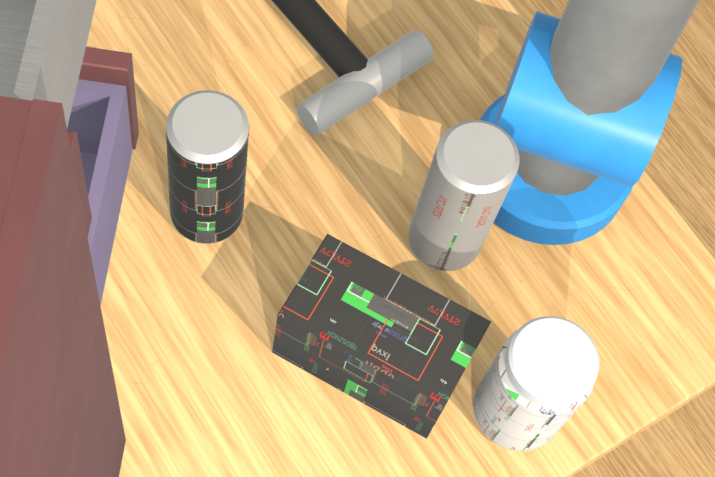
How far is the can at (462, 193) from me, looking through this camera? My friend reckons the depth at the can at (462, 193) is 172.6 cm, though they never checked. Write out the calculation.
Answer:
Actual size ~ 5.1 cm
Edge pixels: (425, 180), (499, 210)
Size in pixels = sqrt((499 - 425)**2 + (210 - 180)**2) = 80 px
Focal length ~ 1360 px
Depth = focal length * actual size / size in pixels = 1360 * 5.1 / 80 = 86.7 cm
